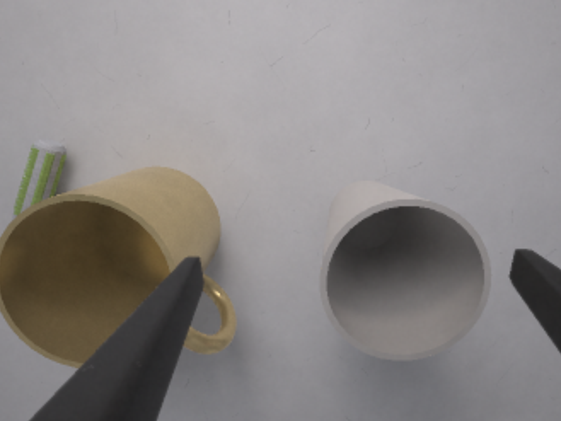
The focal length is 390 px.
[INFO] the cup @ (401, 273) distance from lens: 24 cm
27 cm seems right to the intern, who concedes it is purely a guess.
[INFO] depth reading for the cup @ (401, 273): 24 cm
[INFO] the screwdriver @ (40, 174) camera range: 27 cm
